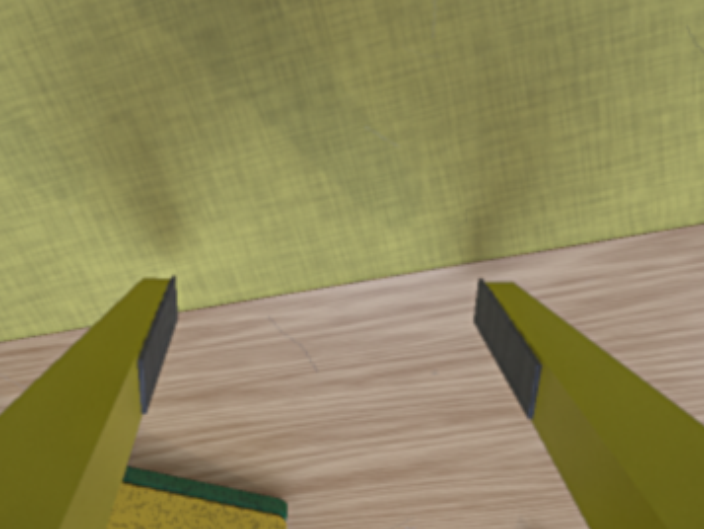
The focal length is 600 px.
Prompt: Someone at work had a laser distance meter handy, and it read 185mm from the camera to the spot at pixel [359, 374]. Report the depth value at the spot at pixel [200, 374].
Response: That's 183mm.

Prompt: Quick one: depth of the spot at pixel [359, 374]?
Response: That's given as 185mm.

